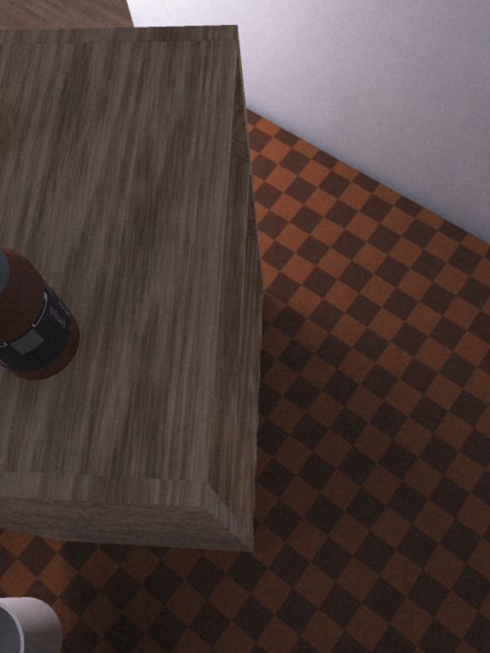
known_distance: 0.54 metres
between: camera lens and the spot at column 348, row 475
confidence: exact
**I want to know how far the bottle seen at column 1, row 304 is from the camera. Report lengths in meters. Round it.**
0.21 metres

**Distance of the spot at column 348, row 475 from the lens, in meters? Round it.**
0.54 metres

